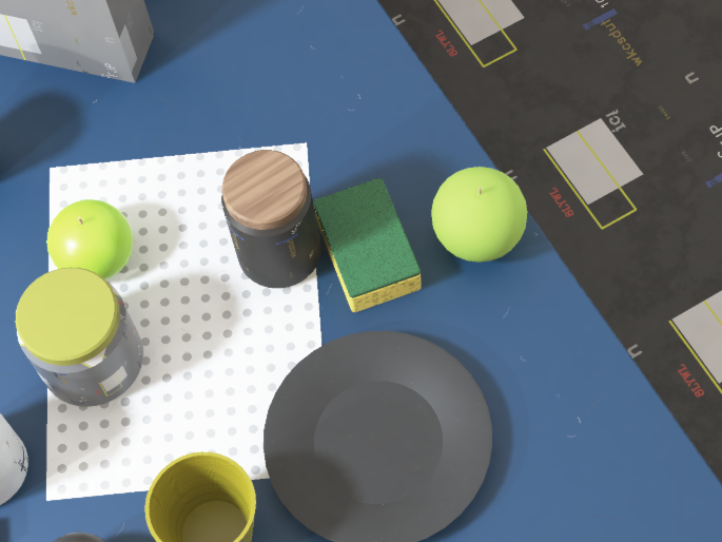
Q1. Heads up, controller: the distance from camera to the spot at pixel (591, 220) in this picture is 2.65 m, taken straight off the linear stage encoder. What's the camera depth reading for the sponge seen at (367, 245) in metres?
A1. 1.72 m.

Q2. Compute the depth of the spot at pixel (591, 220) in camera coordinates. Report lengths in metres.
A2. 2.65 m.

